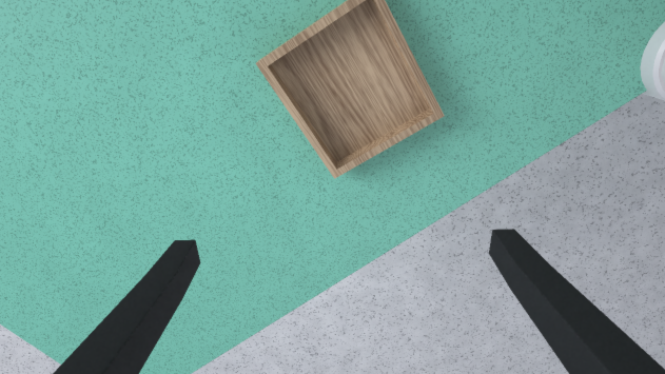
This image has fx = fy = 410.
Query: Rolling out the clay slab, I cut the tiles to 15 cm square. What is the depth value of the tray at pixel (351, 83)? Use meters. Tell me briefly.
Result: That's 0.394 meters.
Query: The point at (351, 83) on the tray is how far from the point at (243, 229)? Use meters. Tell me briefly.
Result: It comes to 0.205 meters.
